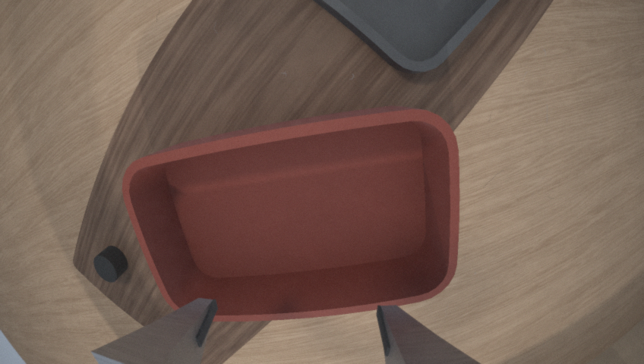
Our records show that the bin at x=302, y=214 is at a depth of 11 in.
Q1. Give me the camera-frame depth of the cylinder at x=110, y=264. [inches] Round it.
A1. 11

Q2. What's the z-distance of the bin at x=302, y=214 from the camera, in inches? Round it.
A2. 11

